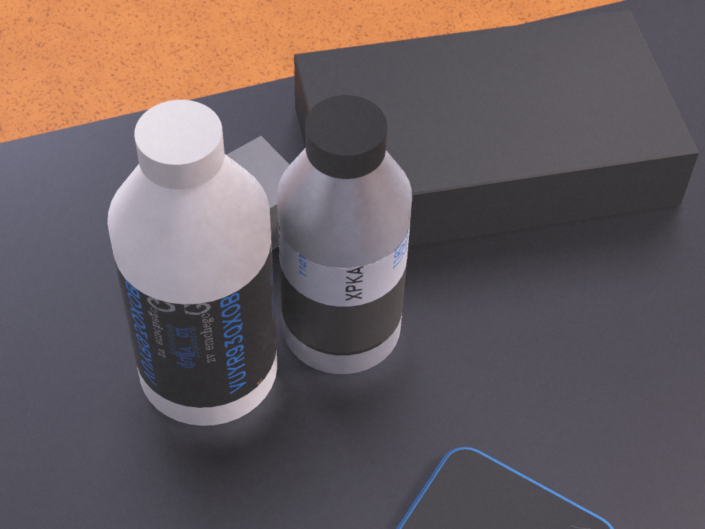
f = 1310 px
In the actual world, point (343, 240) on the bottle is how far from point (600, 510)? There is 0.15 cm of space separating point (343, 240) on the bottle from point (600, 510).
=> It looks closer to 0.155 m, so I'd double-check that 0.15 cm.
